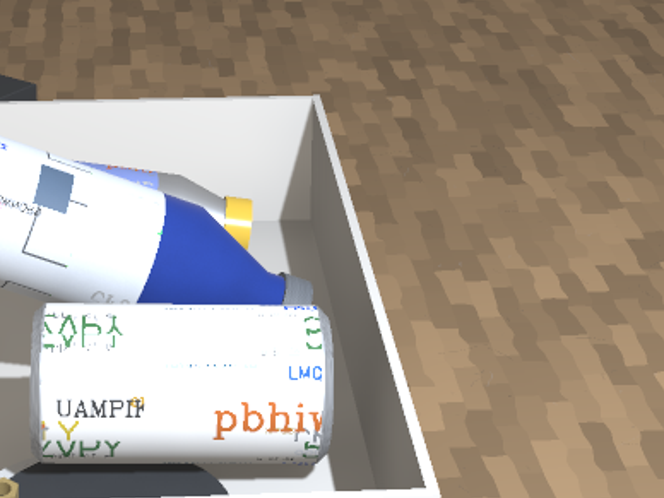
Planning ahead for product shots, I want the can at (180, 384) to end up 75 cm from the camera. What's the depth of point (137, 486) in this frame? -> Its depth is about 75.2 cm.
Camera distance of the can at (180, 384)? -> It's 73.2 cm away.
